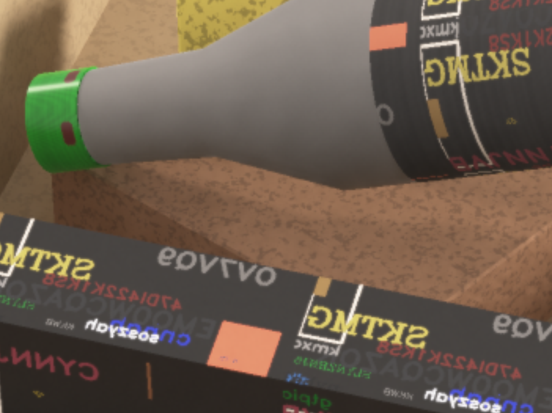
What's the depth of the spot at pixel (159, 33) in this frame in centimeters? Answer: 119.5 cm
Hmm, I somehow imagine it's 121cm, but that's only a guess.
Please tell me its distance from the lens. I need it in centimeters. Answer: 119.5 cm
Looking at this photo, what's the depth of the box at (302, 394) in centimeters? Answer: 88.3 cm
